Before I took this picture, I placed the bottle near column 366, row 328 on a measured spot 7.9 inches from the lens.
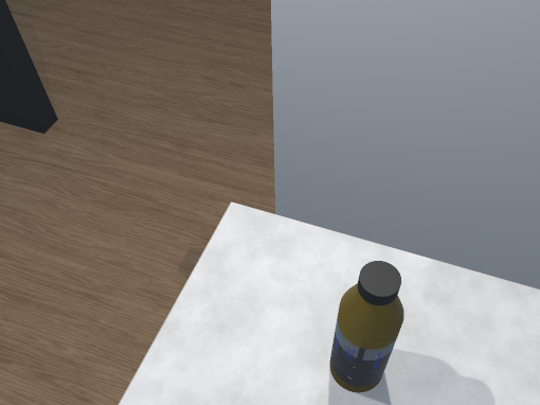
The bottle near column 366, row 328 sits 7.9 inches from the camera.
